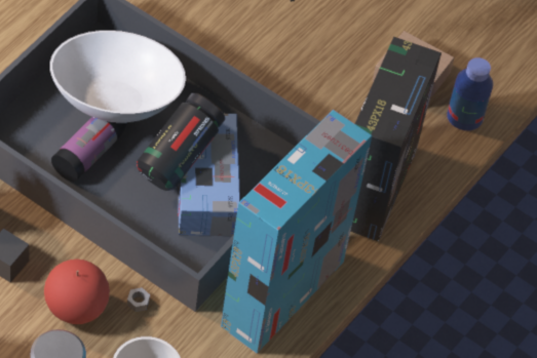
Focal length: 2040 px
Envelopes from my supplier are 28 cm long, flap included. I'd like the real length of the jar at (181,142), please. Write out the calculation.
Depth ≈ 264.0 cm
Edge pixels: (150, 181), (211, 102)
Apparent size = √((211 − 150)² + (181 − 102)²) = 100 px
True size = depth × apparent size / focal length = 264.0 × 100 / 2040 = 12.9 cm
